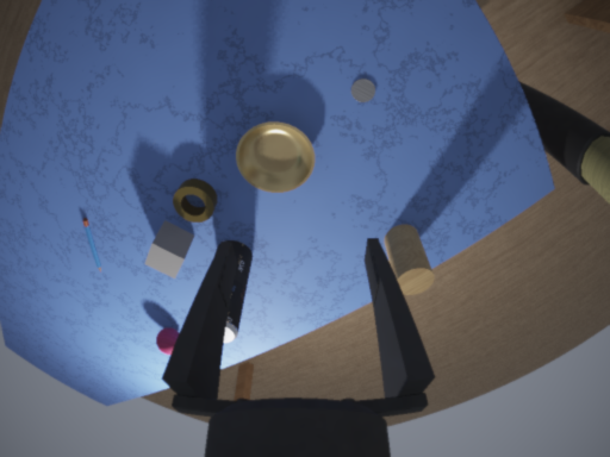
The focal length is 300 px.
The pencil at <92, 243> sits 41.2 cm from the camera.
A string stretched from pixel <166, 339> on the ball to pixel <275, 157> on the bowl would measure 43.1 cm.
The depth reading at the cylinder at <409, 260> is 33.6 cm.
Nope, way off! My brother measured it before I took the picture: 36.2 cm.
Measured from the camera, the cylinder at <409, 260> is 36.2 cm away.
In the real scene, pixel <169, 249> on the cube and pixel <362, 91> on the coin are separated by 31.8 cm, point to point.
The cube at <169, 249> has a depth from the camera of 39 cm.
